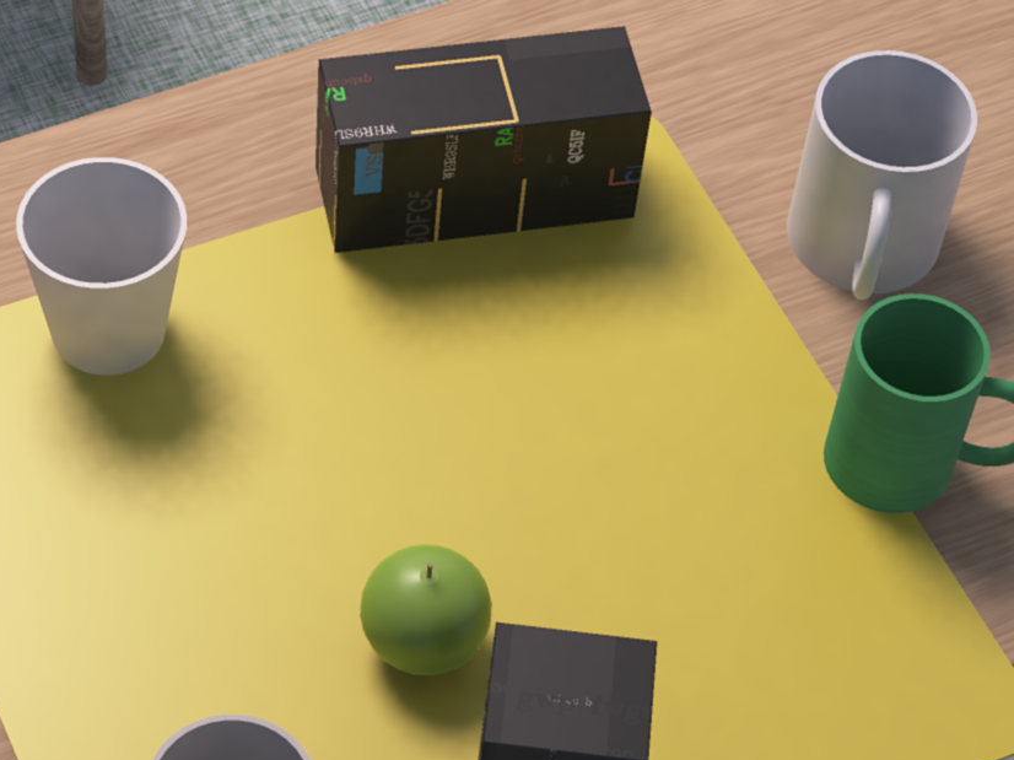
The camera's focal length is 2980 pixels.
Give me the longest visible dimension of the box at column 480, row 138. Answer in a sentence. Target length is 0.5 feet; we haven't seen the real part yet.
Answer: The overall length of the box at column 480, row 138 works out to 0.6 feet.
